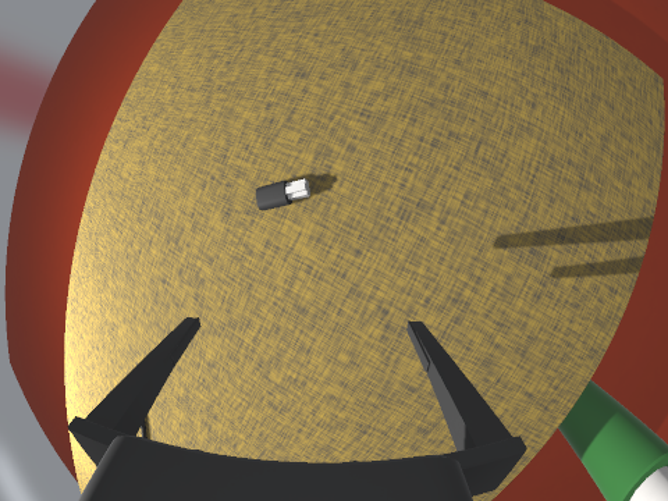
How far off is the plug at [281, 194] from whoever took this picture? 202 millimeters
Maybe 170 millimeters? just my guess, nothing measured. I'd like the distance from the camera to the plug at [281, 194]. 202 millimeters
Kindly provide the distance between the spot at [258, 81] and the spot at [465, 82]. 172 millimeters
